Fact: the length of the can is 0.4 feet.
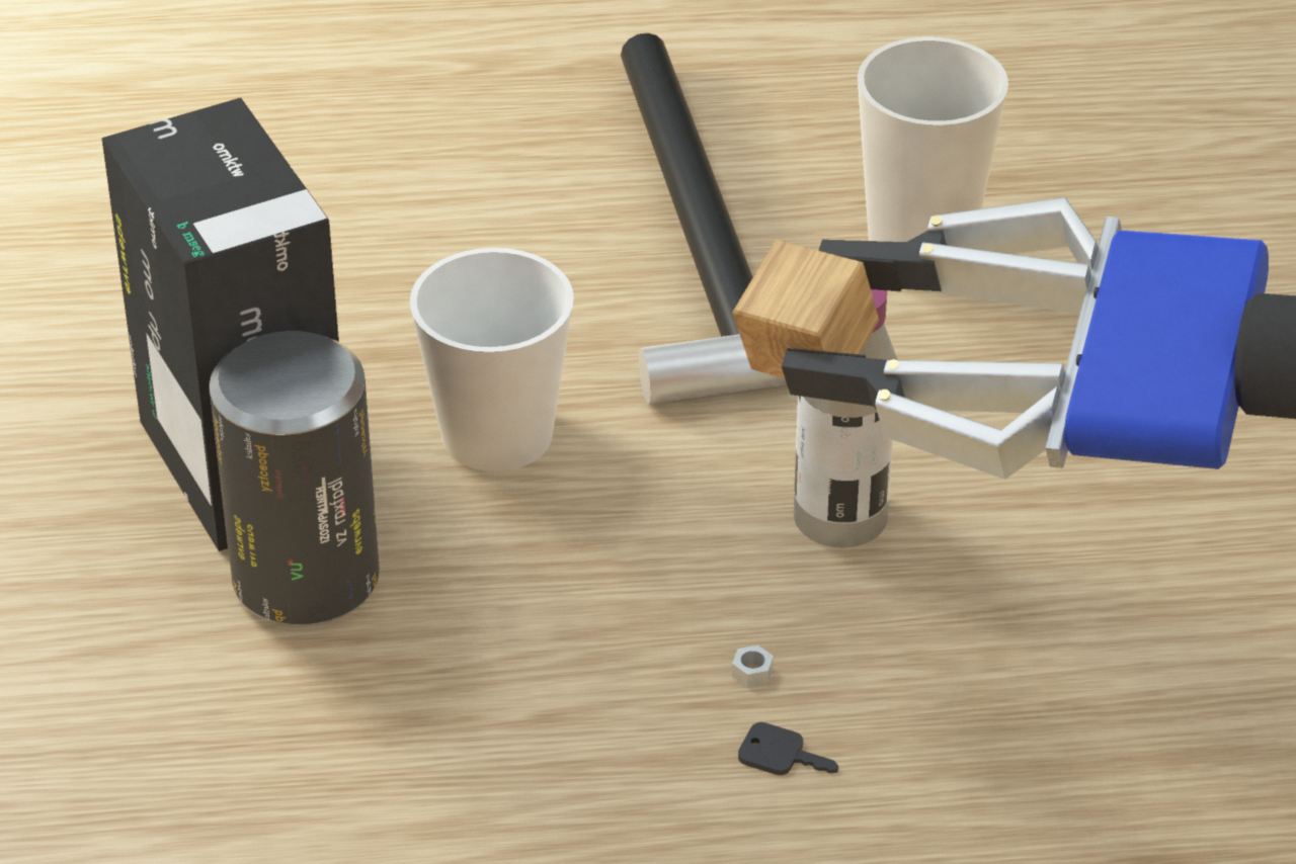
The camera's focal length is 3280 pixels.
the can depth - 4.2 feet
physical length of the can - 0.4 feet
